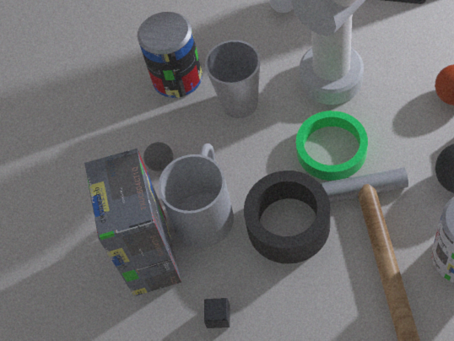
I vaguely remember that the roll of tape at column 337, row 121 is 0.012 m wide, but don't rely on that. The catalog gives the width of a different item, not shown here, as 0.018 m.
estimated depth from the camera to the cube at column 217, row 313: 0.894 m
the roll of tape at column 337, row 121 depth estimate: 1.044 m
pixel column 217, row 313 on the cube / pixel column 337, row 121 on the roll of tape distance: 0.314 m
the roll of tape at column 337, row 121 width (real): 0.094 m
